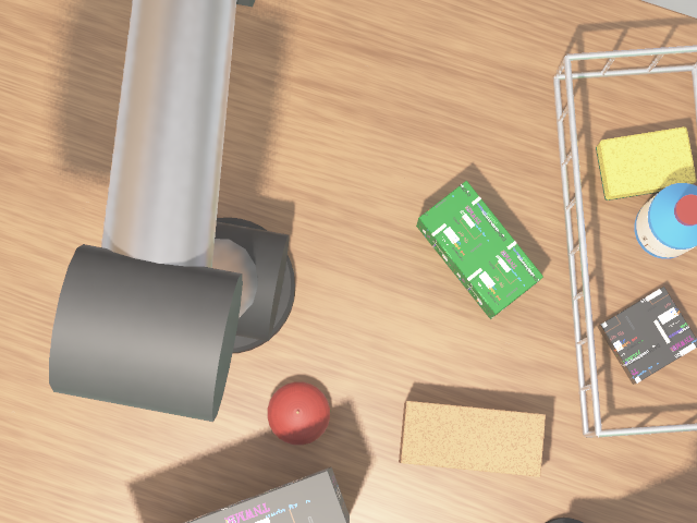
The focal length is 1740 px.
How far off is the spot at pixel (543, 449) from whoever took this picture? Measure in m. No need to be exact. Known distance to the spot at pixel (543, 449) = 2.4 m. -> 2.4 m
